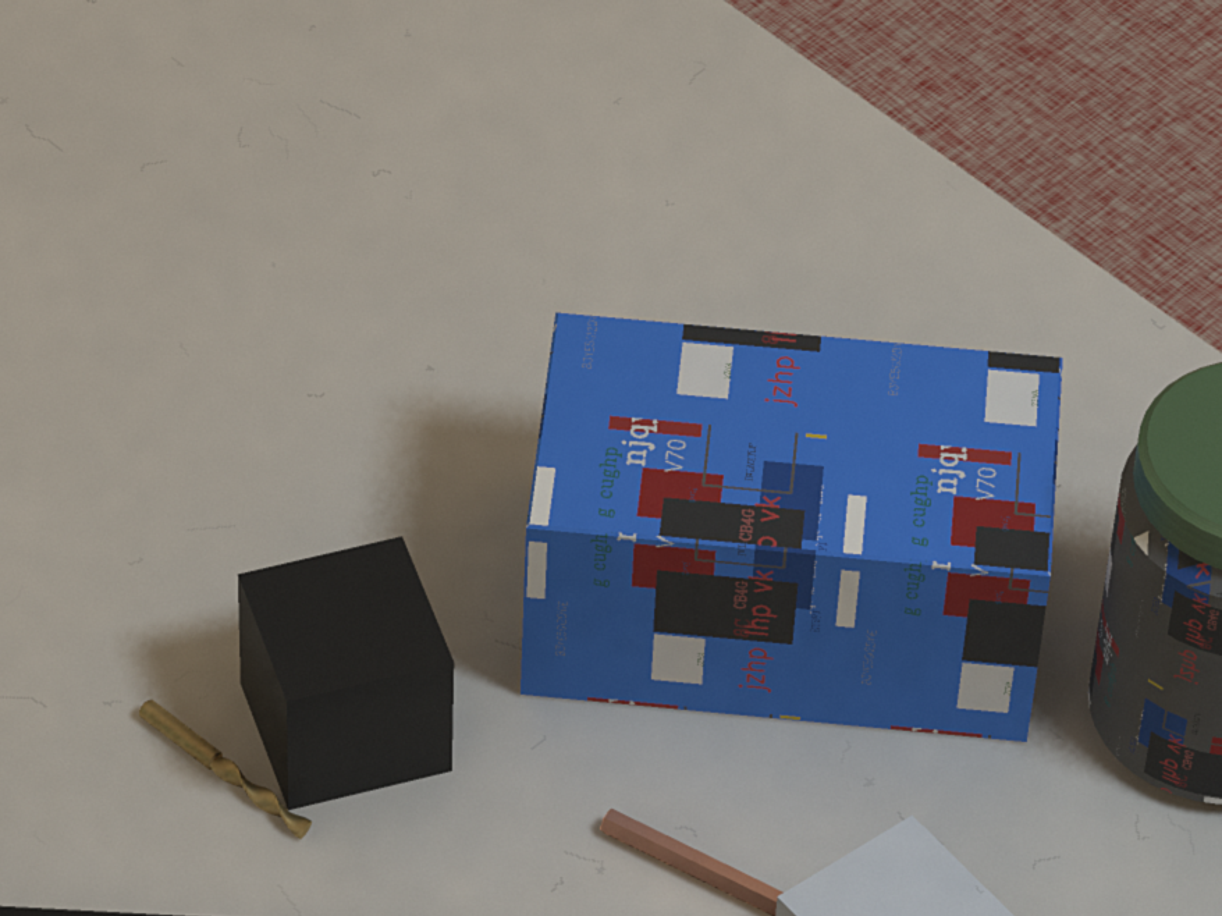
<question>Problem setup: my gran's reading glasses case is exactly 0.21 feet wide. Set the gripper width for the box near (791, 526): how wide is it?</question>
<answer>about 0.4 feet</answer>
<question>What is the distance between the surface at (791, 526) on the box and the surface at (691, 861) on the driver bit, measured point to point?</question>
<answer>about 0.3 feet</answer>
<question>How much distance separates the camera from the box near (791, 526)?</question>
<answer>about 4.6 feet</answer>
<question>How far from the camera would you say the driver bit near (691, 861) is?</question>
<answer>about 4.6 feet</answer>
